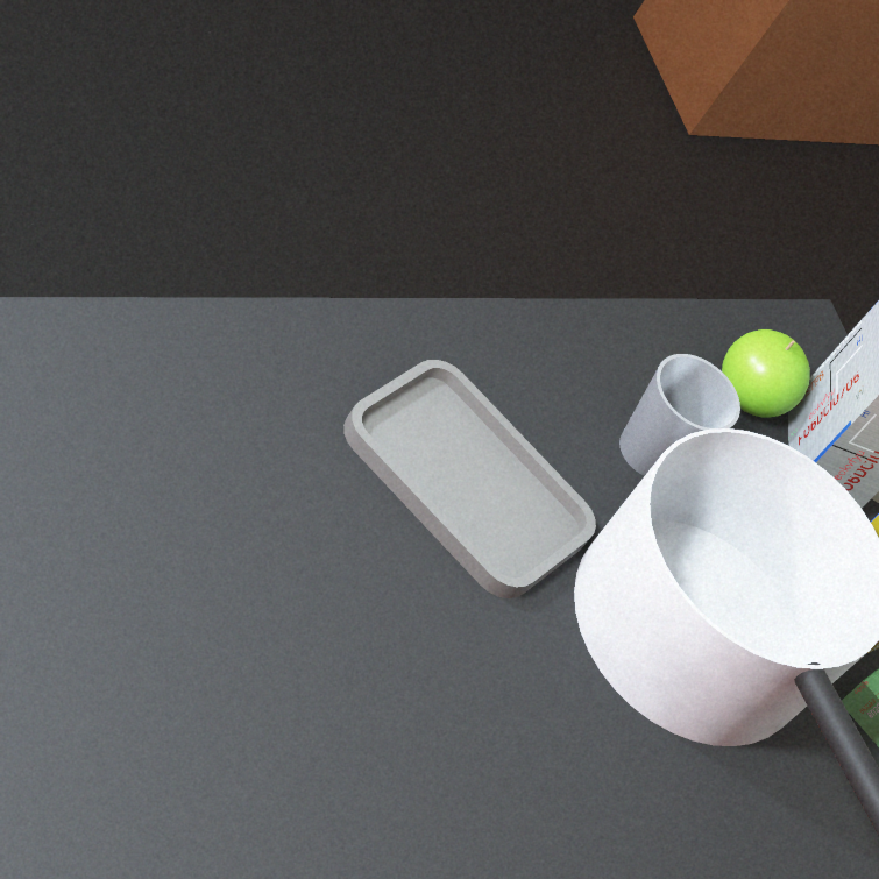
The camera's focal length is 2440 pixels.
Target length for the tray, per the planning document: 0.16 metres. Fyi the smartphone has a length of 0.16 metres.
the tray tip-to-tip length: 0.18 metres
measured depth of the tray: 1.77 metres
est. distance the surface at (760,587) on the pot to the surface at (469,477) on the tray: 0.24 metres
